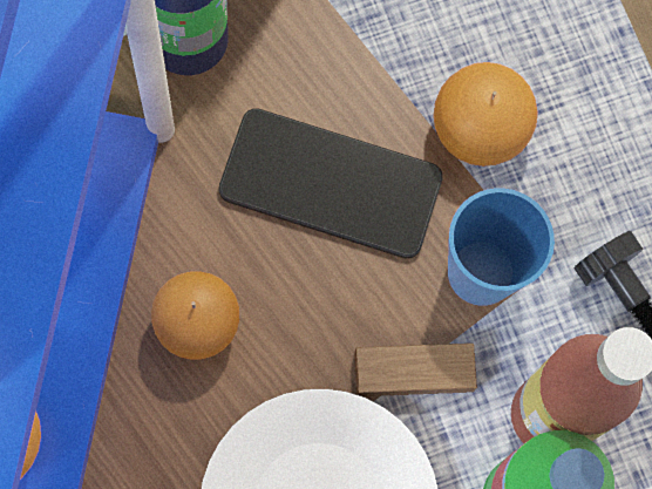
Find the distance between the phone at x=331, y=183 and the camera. 111 centimeters.
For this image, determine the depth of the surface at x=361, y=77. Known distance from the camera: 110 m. 110 m can't be right. It looks like about 114.1 centimeters.
